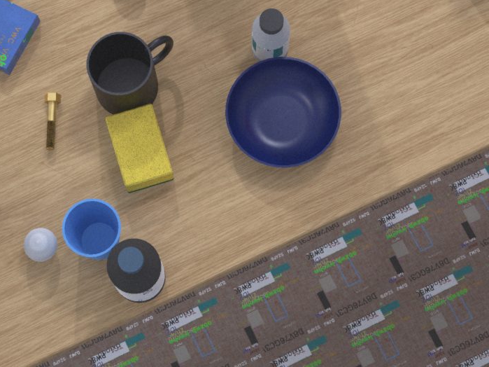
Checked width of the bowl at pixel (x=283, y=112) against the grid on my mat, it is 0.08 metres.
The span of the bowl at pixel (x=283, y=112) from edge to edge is 0.08 metres.
